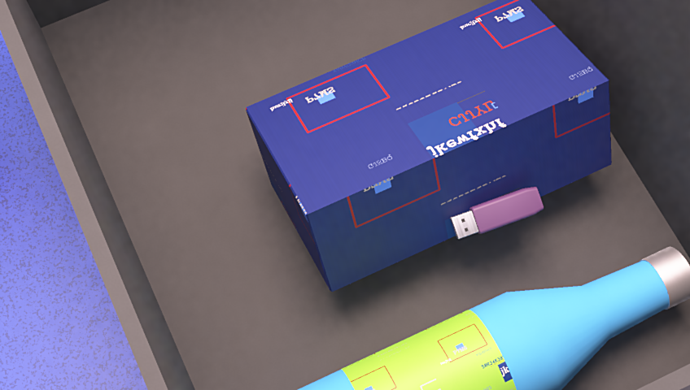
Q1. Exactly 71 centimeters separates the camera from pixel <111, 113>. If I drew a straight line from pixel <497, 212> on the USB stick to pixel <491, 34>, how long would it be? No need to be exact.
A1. 10 centimeters

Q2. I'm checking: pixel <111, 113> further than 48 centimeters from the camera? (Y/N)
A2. Y

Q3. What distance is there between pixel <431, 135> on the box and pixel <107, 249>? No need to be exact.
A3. 21 centimeters

